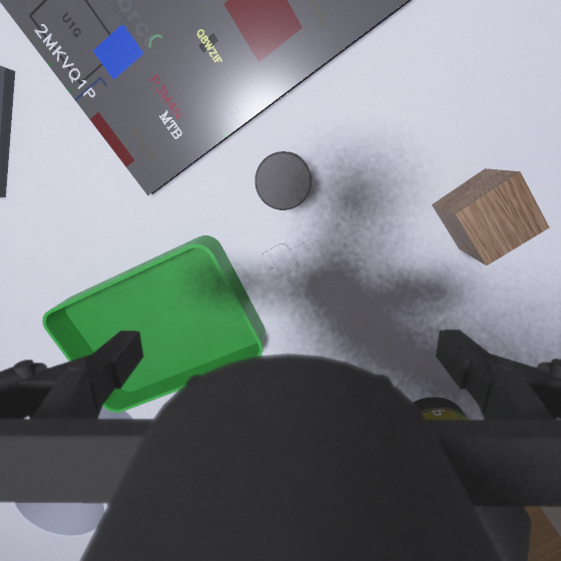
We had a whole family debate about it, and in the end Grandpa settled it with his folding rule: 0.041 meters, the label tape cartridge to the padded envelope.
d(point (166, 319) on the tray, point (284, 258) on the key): 0.122 meters
